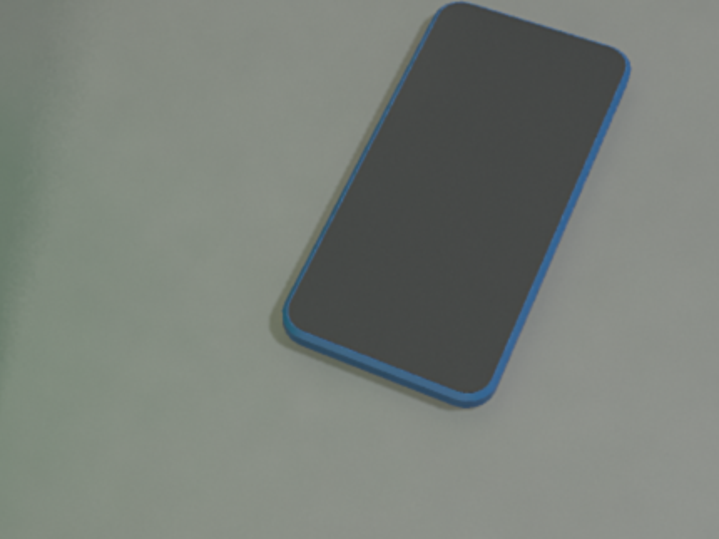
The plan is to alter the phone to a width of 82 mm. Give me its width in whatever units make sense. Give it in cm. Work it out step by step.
Distance ~ 50.4 cm
Edge pixels: (362, 155), (559, 239)
Size in the image = sqrt((559 - 362)**2 + (239 - 155)**2) = 214 px
Focal length ~ 1510 px
Real size = distance * size in the image / focal length = 50.4 * 214 / 1510 = 7.1 cm
